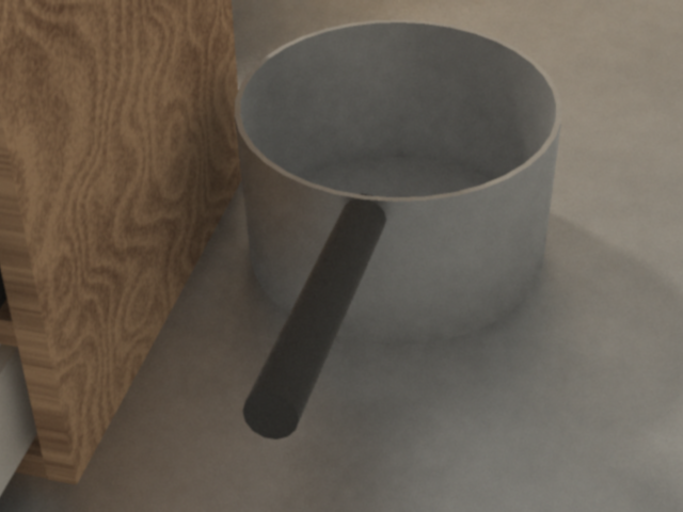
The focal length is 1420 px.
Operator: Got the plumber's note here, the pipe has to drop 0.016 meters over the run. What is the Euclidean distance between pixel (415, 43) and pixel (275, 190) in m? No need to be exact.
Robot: 0.16 meters
